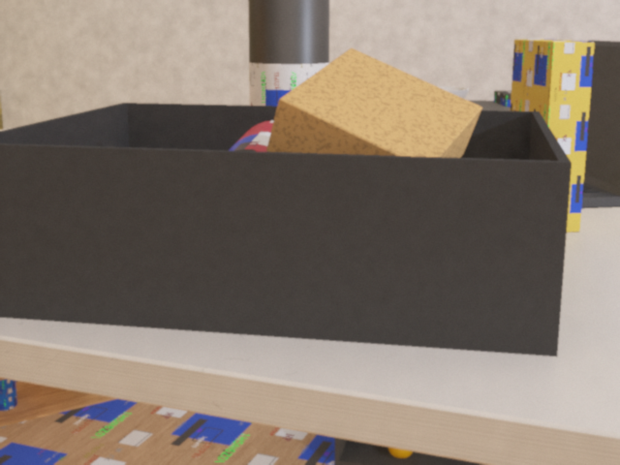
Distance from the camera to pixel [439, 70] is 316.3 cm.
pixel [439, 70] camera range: 316.3 cm
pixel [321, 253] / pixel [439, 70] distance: 282.7 cm
